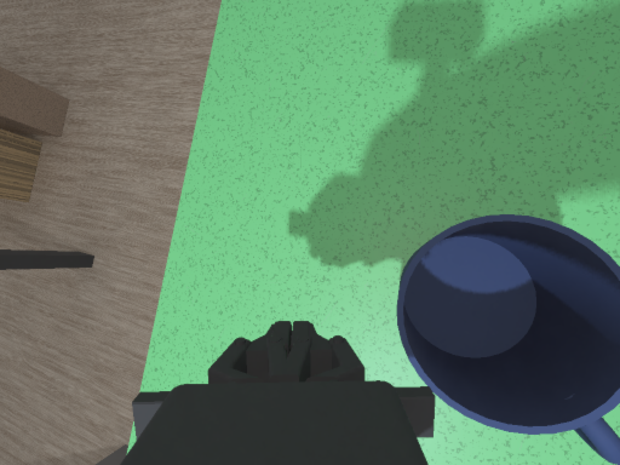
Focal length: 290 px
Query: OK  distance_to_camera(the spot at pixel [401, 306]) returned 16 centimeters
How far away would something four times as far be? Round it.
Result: 64 centimeters.
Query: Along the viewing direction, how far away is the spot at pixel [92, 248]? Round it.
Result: About 188 centimeters.
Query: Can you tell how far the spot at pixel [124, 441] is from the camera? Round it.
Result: About 167 centimeters.
